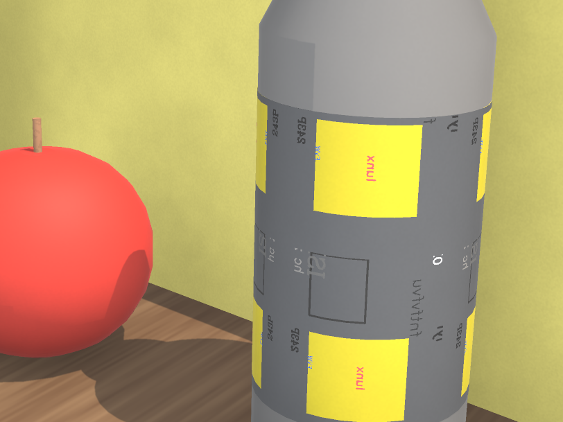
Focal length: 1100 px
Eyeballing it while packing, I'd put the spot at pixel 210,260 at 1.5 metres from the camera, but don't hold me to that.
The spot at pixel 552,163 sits 0.283 metres from the camera.
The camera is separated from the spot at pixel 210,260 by 0.379 metres.
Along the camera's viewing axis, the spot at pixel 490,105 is 0.265 metres out.
